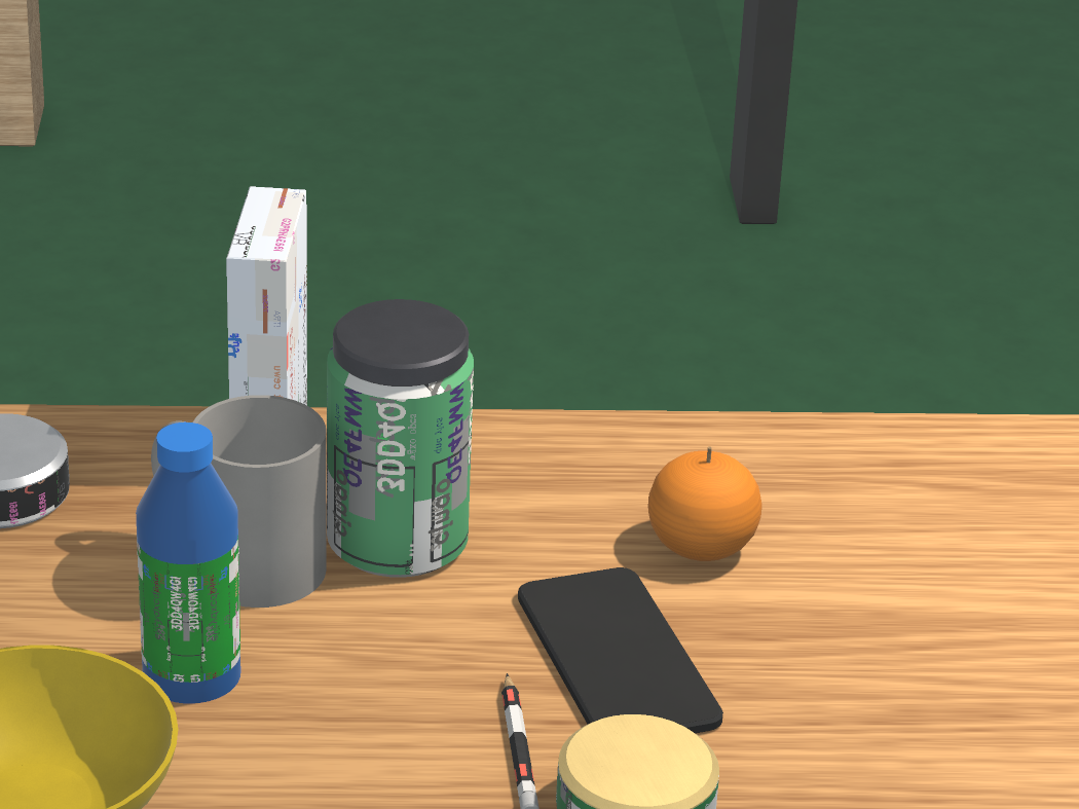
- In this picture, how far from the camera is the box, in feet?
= 5.6
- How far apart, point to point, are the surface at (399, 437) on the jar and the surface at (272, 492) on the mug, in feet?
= 0.3
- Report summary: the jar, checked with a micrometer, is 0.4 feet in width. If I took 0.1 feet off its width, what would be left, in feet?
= 0.3
